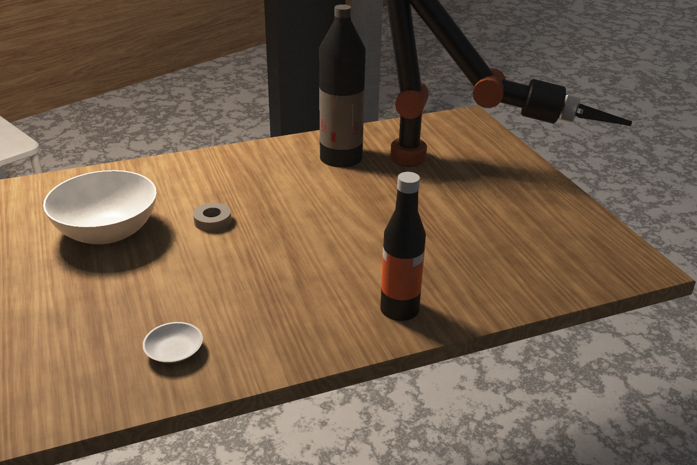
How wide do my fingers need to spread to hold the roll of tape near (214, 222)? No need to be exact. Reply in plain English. The roll of tape near (214, 222) has a width of 7 centimeters.
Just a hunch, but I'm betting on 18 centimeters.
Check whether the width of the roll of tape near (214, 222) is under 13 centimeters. Yes.
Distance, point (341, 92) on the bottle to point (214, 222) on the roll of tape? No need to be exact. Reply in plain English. In the real scene, point (341, 92) on the bottle and point (214, 222) on the roll of tape are separated by 35 centimeters, point to point.
